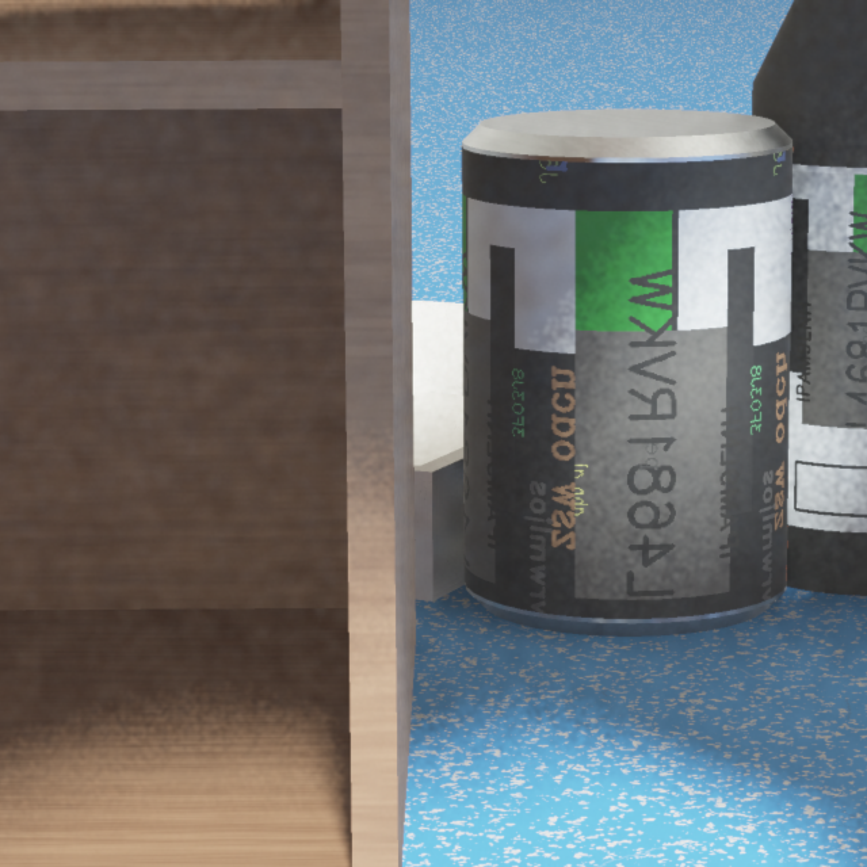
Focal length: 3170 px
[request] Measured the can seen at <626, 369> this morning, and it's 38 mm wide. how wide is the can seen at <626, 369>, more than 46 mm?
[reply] no
